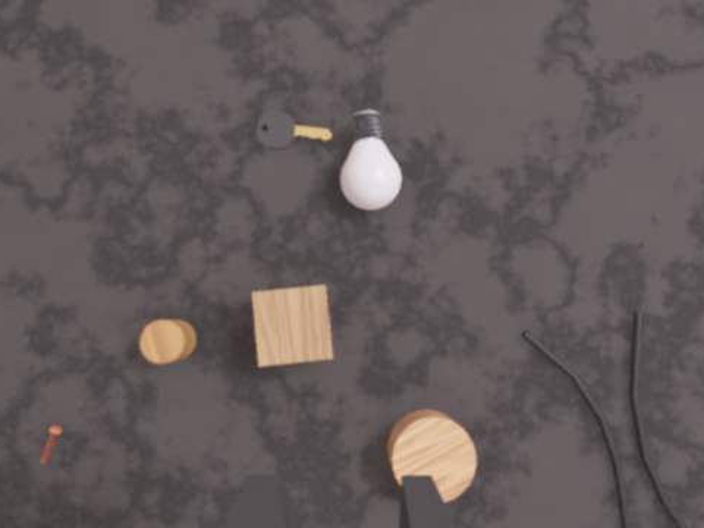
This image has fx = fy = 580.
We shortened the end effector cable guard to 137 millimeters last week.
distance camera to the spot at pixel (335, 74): 354 millimeters.
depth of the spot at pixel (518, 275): 347 millimeters.
